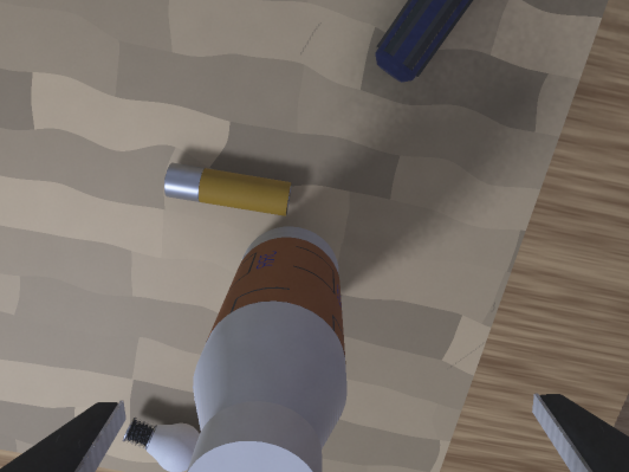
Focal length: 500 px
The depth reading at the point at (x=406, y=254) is 0.224 m.
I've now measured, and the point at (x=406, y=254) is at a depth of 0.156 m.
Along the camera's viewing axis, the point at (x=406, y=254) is 0.156 m out.
